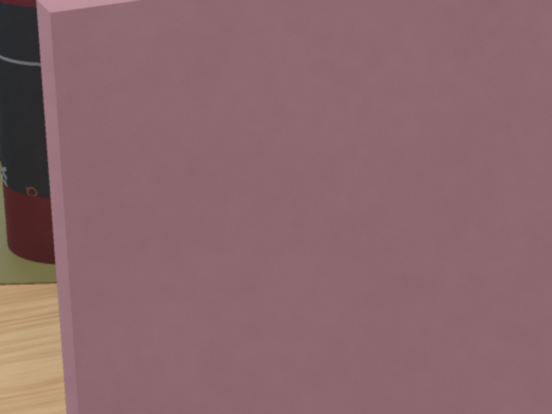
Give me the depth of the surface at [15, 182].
approximately 148 centimetres
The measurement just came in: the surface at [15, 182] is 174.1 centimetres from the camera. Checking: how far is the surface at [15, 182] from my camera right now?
174.1 centimetres
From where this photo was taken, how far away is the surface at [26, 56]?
approximately 169.8 centimetres
